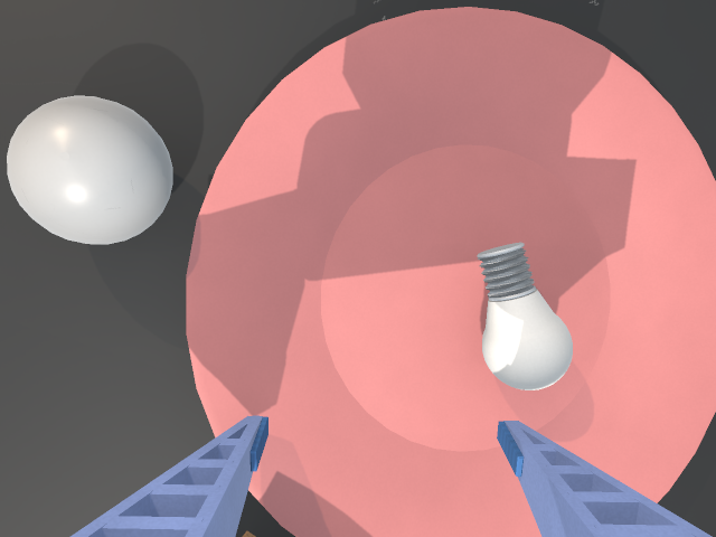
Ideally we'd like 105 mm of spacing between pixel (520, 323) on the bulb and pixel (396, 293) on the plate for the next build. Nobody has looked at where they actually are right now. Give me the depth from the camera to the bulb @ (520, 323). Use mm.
approximately 157 mm
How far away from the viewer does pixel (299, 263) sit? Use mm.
approximately 166 mm
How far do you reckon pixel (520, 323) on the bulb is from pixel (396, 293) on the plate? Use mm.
approximately 45 mm
